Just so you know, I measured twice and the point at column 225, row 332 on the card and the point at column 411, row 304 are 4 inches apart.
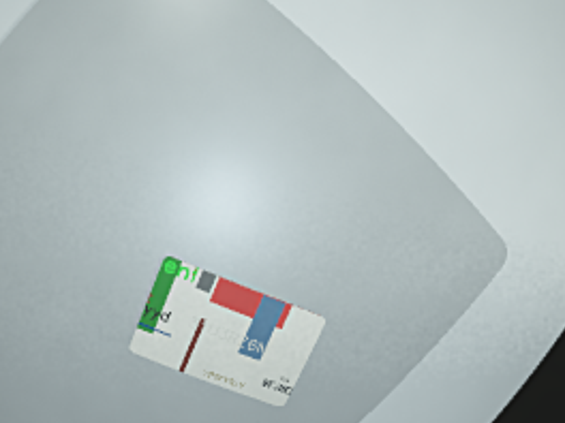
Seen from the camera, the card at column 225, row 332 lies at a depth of 9 inches.
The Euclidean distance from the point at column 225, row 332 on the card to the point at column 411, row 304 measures 4 inches.
